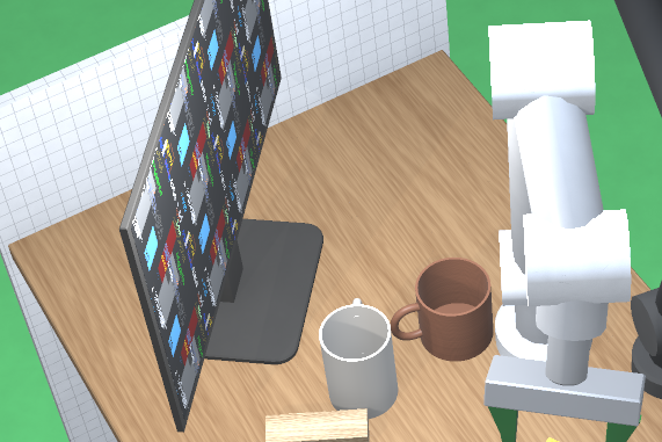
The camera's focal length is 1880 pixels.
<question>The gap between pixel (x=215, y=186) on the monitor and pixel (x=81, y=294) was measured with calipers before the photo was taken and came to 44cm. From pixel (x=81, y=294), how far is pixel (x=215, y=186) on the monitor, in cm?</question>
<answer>44</answer>
